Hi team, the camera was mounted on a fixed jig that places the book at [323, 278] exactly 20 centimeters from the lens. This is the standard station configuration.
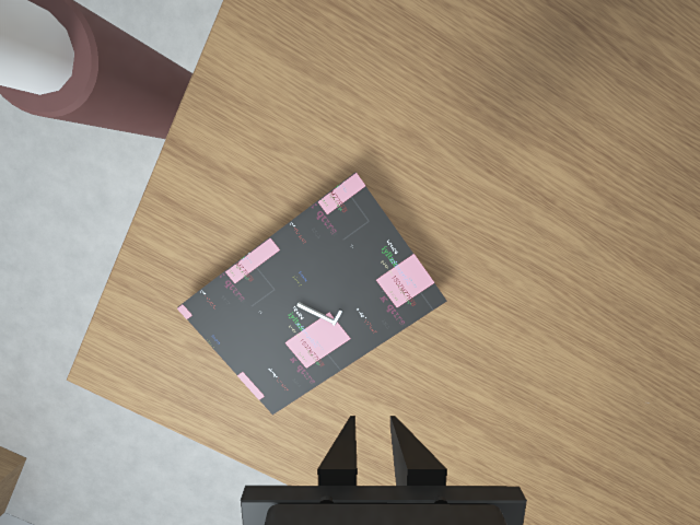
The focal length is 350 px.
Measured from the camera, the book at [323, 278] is 20 centimeters away.
